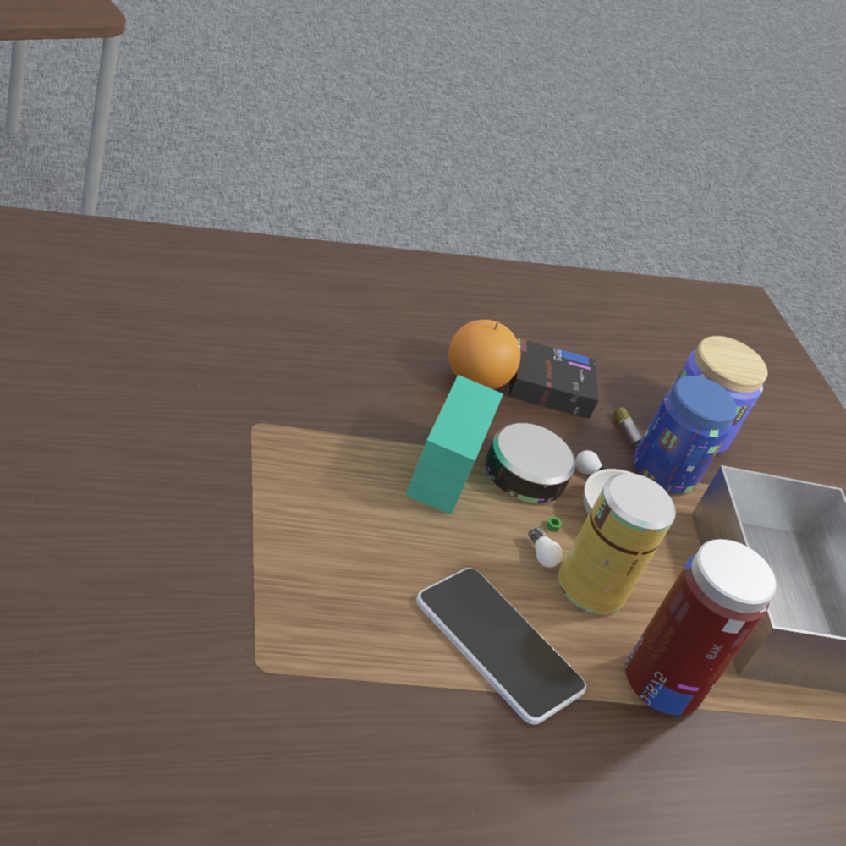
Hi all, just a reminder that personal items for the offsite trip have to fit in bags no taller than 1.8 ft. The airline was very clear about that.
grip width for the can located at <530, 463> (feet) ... 0.3
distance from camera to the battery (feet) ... 4.4
